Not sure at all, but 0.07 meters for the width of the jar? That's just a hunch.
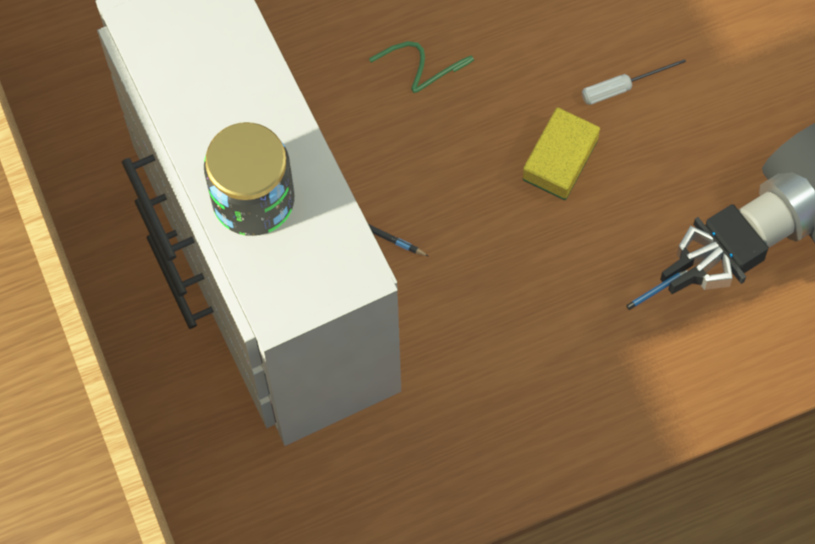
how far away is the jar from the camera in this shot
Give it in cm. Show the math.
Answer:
True size ≈ 8.7 cm
Edge pixels: (207, 186), (291, 172)
Size in the image = √((291 - 207)² + (186 - 172)²) = 85 px
Focal length ≈ 2270 px
Distance from the camera = focal length · true size / size in the image = 2270 · 8.7 / 85 = 232.3 cm
